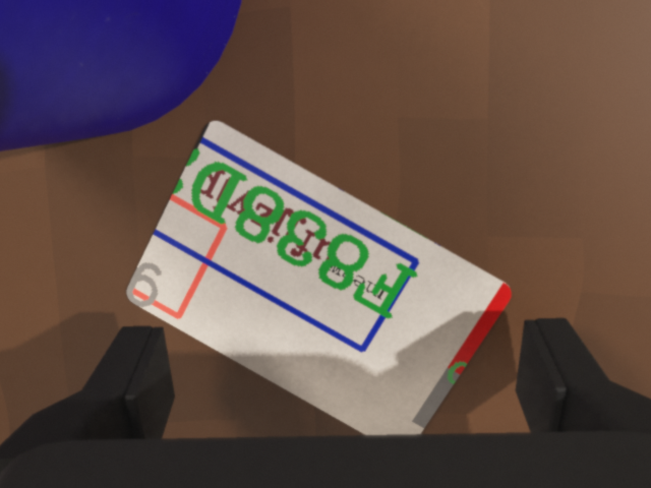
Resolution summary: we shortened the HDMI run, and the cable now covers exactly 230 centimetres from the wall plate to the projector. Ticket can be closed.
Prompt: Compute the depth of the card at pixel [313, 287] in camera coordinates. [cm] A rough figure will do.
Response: 17

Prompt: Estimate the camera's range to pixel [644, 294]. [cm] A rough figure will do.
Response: 16

